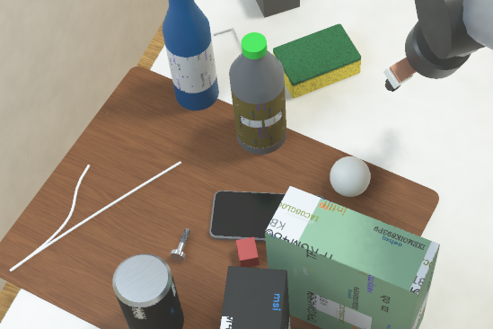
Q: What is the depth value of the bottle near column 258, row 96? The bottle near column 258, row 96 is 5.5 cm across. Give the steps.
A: Physical size = 5.5 cm (your figure)
Opposite edges: (232, 95), (283, 91)
Apparent size = √((283 - 232)² + (95 - 91)²) = 51 px
Focal length ≈ 990 px
Depth = focal length × physical size / apparent size = 990 × 5.5 / 51 = 106.8 cm
